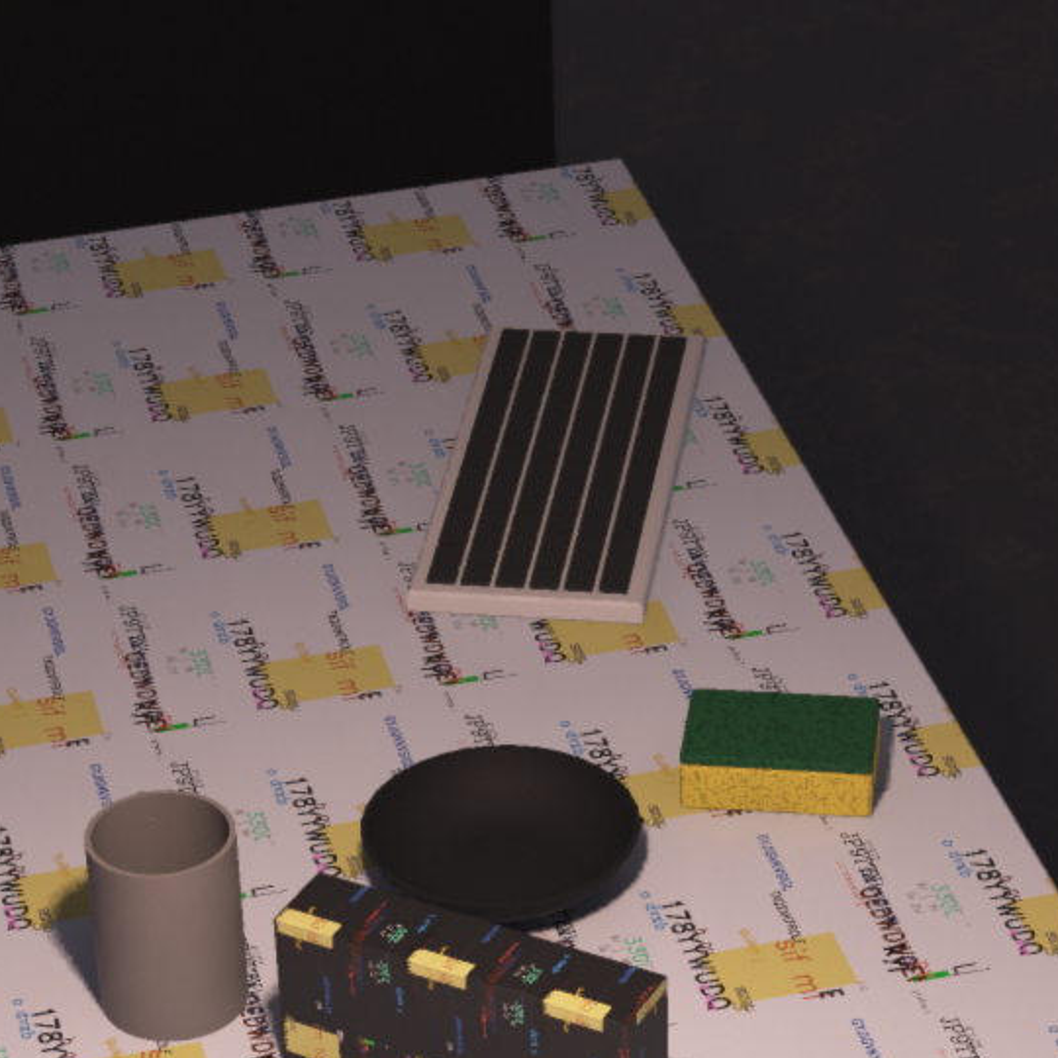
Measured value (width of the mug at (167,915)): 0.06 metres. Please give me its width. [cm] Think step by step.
True span ≈ 6.0 cm (given)
No estimate is needed, so the answer is 6.0 cm.
